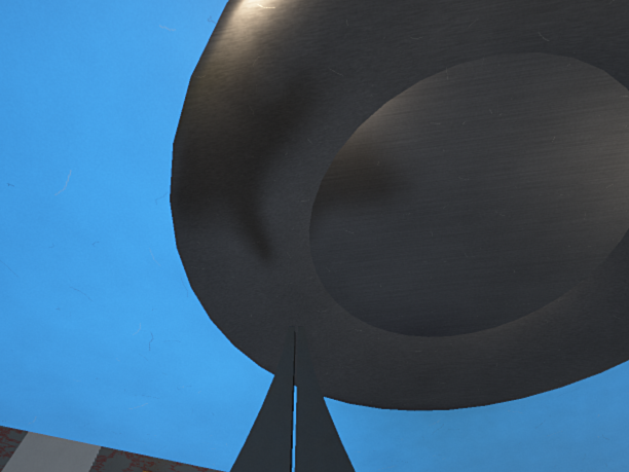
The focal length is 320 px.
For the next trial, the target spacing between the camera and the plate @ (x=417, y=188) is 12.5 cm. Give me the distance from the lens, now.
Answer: Around 11.3 cm
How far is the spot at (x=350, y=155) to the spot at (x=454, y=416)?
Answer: Around 20 cm
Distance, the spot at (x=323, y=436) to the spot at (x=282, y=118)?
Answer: Around 8.5 cm
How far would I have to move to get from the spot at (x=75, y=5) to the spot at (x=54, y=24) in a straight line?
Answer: Around 0.8 cm
